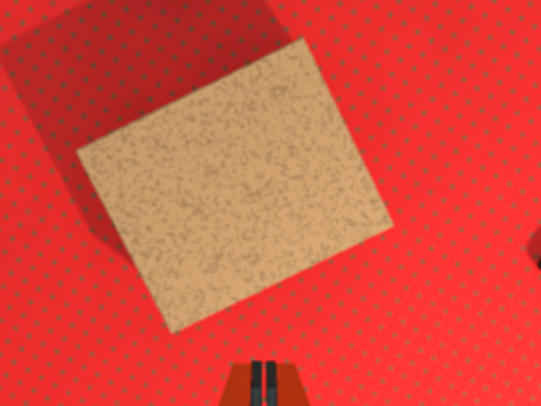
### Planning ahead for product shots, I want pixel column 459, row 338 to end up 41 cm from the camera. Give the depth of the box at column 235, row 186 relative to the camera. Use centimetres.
approx. 31.8 cm

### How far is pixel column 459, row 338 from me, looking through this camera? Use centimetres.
approx. 39.2 cm

